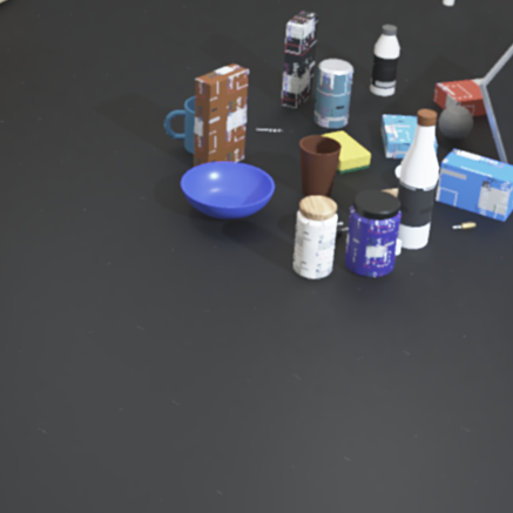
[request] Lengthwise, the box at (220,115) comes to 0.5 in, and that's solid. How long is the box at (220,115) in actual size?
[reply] About 0.5 feet, going by the photo. Is 0.5 in a typo?
